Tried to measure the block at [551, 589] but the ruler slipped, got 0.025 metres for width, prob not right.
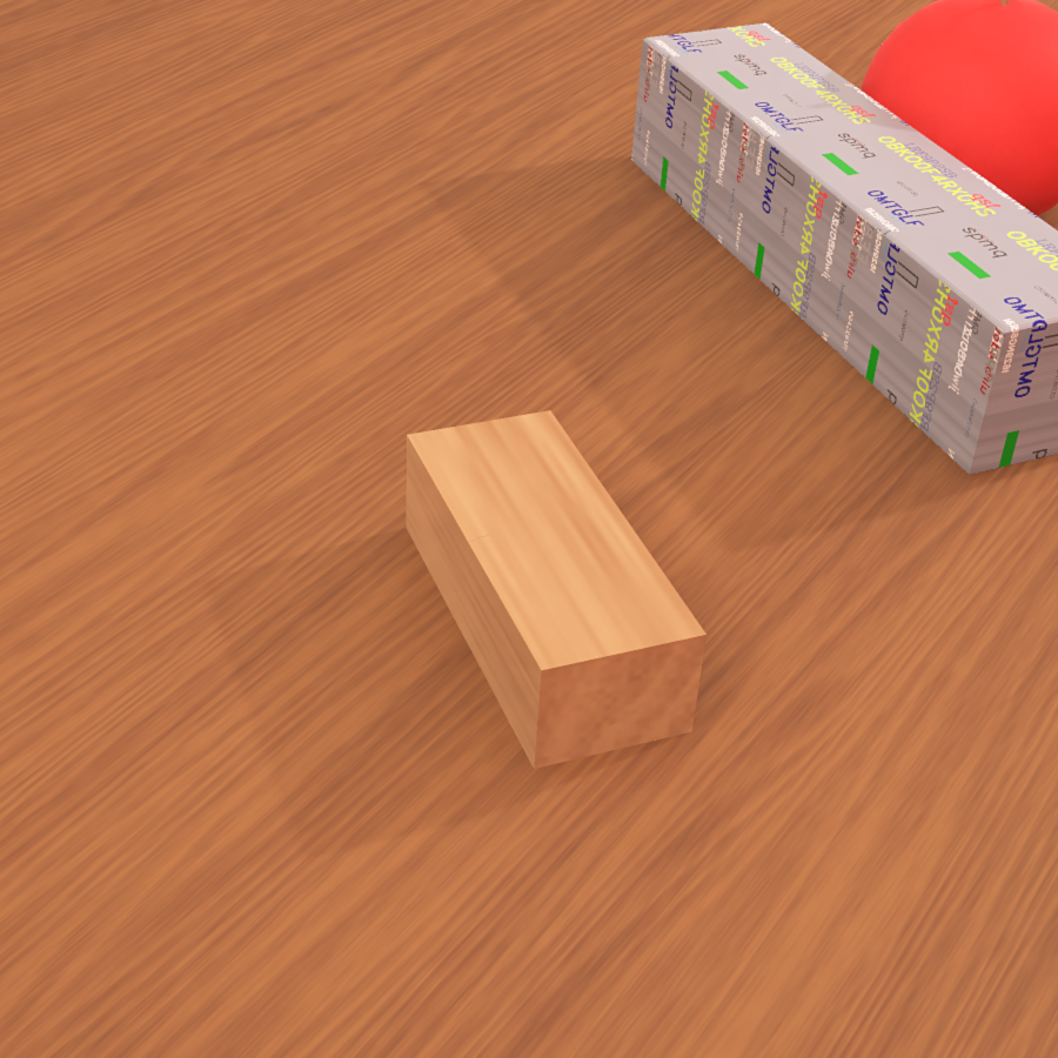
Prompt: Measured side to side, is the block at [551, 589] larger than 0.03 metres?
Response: yes

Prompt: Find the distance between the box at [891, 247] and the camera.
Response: 0.422 metres

